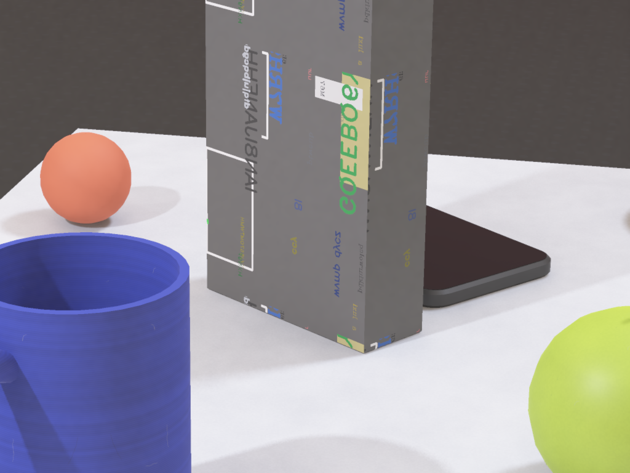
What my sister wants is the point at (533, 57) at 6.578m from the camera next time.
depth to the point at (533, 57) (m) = 3.683
